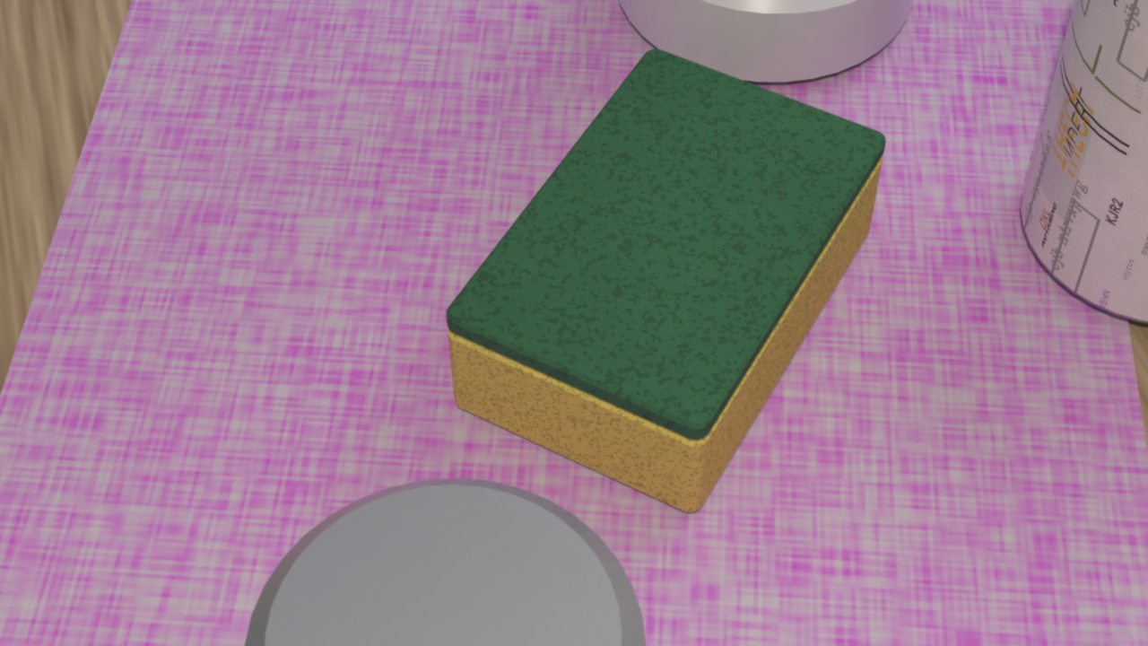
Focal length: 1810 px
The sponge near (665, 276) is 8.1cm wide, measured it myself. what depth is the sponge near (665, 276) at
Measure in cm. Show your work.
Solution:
Real size = 8.1 cm (as stated)
Opposite edges: (539, 190), (797, 347)
Size in pixels = √((797 - 539)² + (347 - 190)²) = 302 px
Distance from the camera = focal length × real size / size in pixels = 1810 × 8.1 / 302 = 48.5 cm
